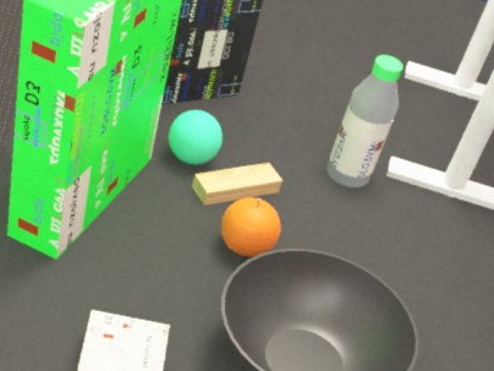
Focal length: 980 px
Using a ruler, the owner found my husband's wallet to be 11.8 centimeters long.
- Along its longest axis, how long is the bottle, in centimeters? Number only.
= 15.7
